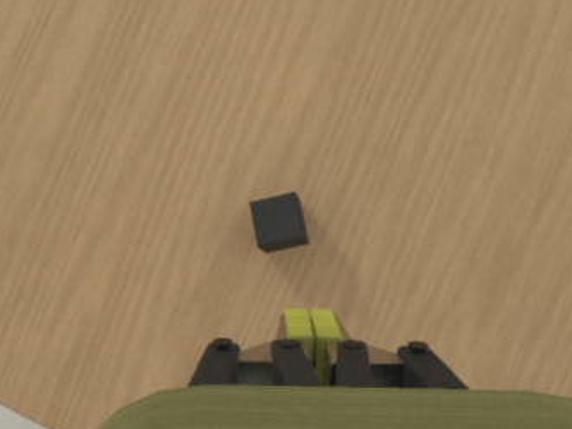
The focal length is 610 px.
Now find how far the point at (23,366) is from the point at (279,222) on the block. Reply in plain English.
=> Around 19.4cm.
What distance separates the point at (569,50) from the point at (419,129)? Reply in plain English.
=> Close to 9.4cm.
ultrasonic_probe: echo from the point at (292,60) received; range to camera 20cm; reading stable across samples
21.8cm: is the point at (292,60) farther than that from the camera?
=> Nope.
